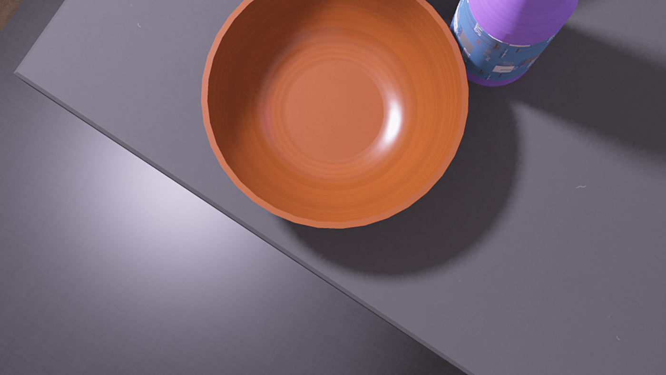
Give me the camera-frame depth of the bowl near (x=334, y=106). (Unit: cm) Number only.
58.6
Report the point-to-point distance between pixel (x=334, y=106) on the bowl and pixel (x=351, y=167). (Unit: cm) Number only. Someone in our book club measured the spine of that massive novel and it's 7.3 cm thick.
3.4
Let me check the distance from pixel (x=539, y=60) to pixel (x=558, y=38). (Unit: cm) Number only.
1.6
